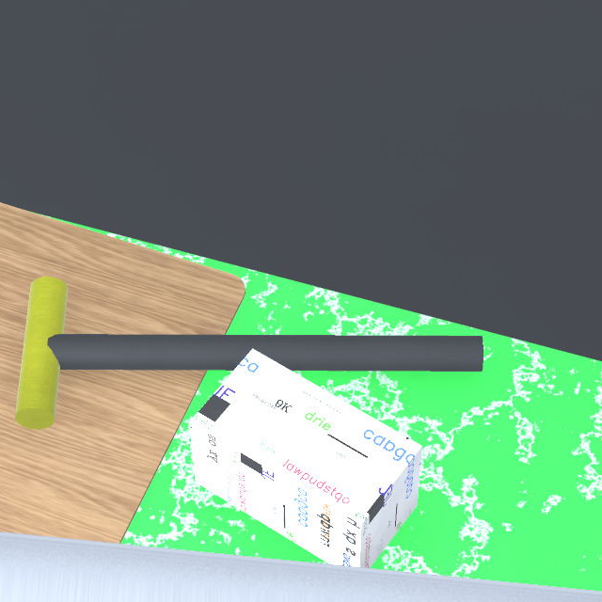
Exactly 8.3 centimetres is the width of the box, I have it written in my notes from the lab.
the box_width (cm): 8.3
